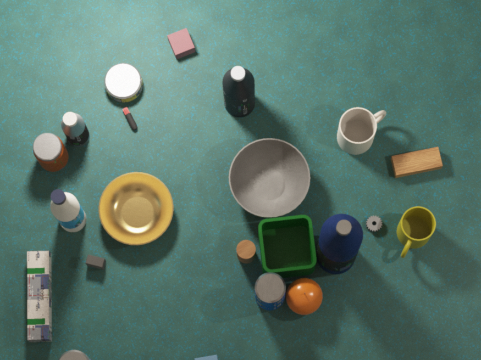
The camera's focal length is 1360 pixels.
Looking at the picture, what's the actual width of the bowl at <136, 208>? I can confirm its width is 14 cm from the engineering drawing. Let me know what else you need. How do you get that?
Physical size = 14.0 cm (your figure)
There's nothing to calculate: the width is 14.0 cm.
